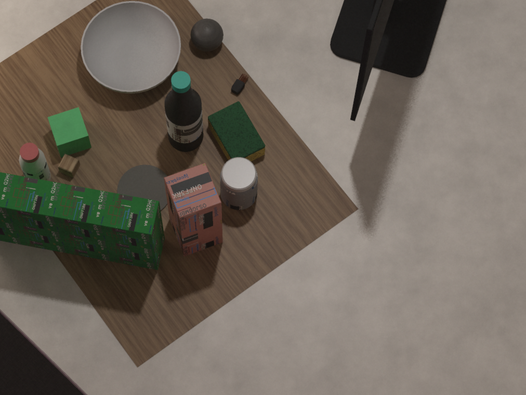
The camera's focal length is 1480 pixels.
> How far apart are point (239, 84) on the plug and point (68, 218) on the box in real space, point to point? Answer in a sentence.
The direct distance between point (239, 84) on the plug and point (68, 218) on the box works out to 0.43 m.
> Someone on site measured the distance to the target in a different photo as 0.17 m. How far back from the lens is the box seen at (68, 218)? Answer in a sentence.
The box seen at (68, 218) has a depth from the camera of 2.26 m.
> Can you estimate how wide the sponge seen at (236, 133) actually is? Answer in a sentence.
The sponge seen at (236, 133) has a width of 0.07 m.
